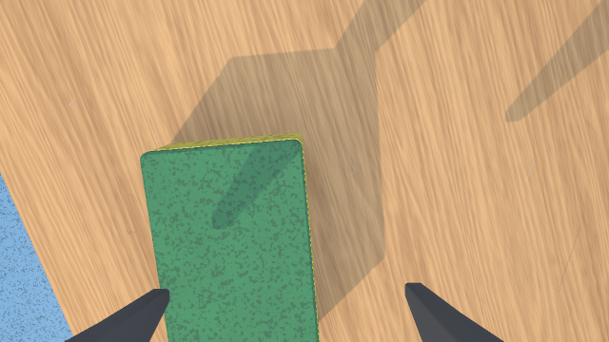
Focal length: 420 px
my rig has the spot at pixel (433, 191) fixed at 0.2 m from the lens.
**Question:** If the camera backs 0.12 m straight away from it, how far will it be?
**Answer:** Going by the figure you gave, it's 0.32 m.

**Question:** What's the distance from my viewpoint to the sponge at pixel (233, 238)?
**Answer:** The distance between the lens and the sponge at pixel (233, 238) is 0.17 m.

